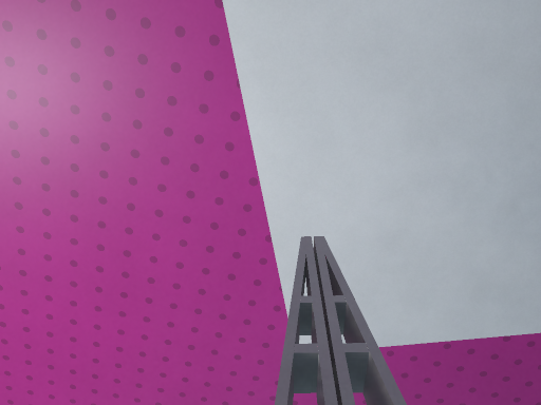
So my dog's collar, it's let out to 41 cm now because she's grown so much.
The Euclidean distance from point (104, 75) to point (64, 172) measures 5.9 cm.
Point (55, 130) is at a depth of 19.3 cm.
